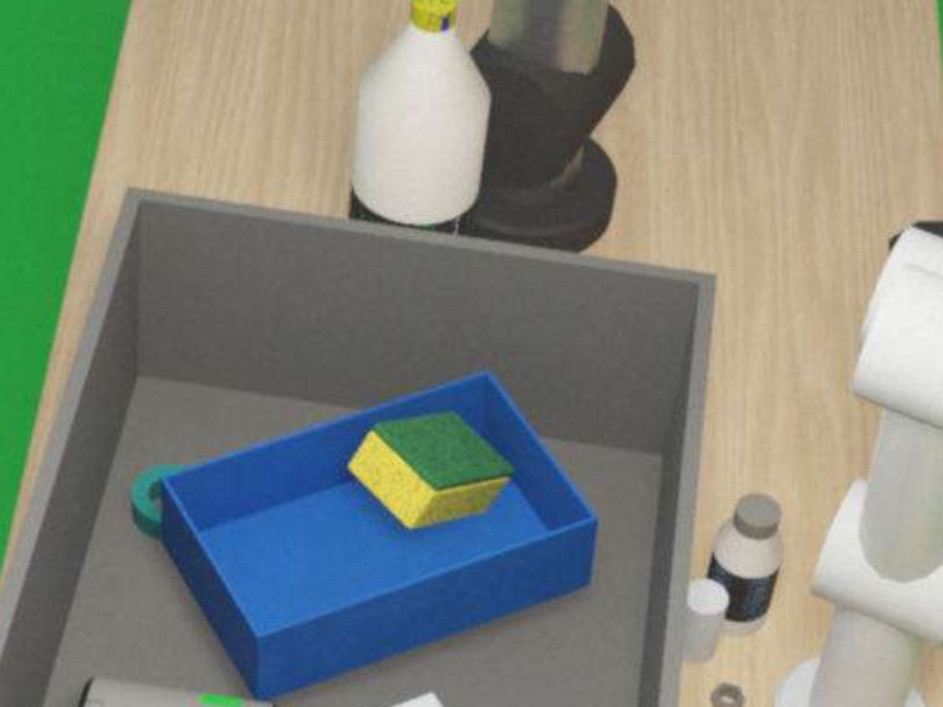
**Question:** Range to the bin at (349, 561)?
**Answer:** around 1.85 m

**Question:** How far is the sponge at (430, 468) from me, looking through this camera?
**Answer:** around 1.8 m

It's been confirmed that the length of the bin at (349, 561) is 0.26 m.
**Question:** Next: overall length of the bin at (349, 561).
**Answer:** 0.26 m

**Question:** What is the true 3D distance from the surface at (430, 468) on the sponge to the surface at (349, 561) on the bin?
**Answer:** around 0.09 m

